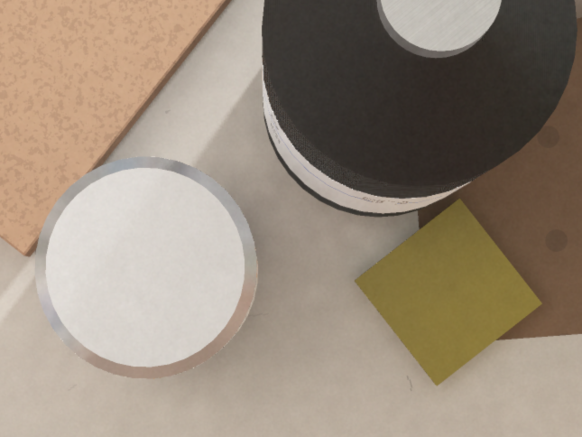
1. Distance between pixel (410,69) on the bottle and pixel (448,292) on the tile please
28.3 centimeters.
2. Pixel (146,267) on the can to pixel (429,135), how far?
17.1 centimeters.
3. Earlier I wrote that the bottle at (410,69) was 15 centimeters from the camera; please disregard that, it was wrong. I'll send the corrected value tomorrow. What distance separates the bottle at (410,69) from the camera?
59.3 centimeters.
